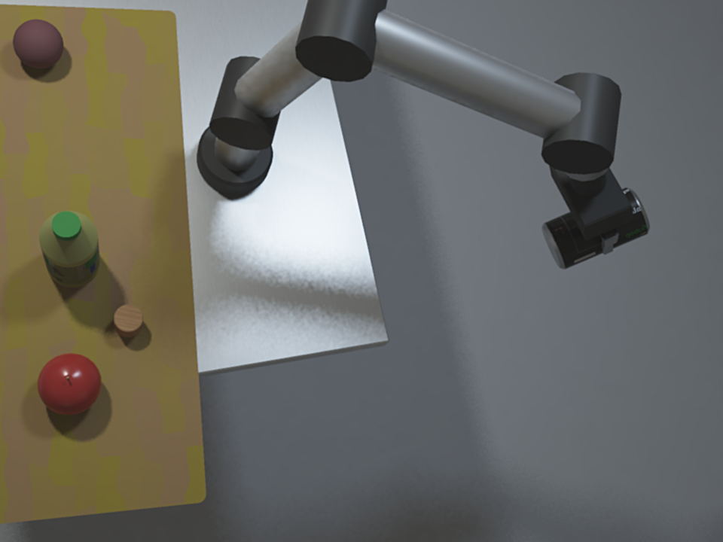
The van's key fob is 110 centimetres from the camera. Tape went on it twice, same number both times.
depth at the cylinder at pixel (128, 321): 105.9 centimetres
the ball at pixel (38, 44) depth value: 110.4 centimetres
